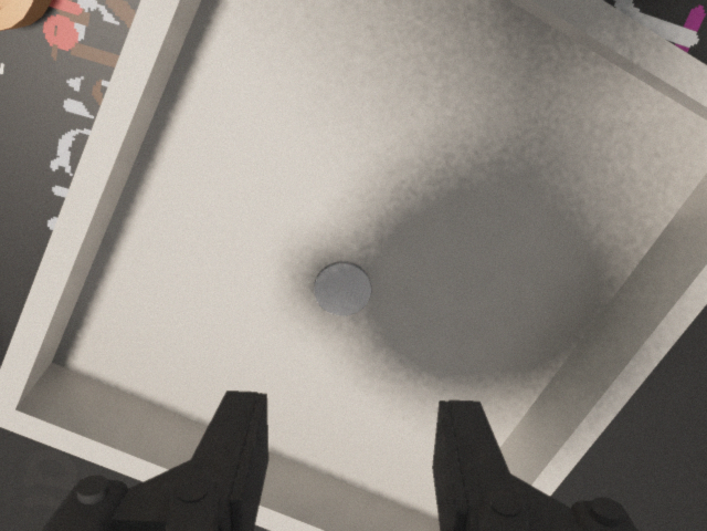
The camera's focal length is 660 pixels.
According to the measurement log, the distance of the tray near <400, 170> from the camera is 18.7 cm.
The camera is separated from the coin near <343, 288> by 19.9 cm.
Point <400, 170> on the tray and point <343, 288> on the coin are 3.9 cm apart.
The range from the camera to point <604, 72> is 17.8 cm.
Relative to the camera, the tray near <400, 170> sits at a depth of 18.7 cm.
